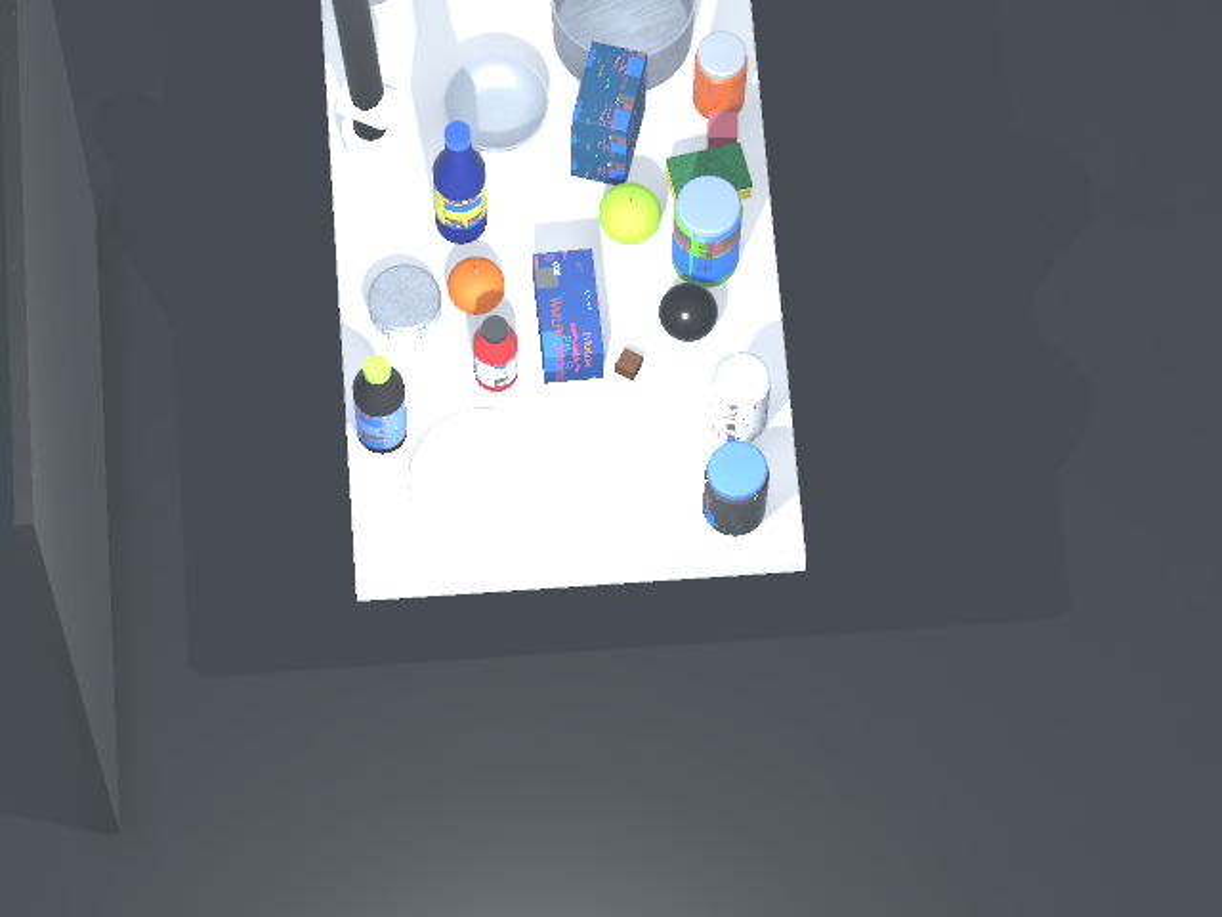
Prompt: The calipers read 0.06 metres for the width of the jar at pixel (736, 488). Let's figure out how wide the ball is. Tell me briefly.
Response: 0.05 metres wide.

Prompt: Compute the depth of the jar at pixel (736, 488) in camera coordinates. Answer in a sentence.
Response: That's 4.37 metres.

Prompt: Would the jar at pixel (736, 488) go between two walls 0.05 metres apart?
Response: no

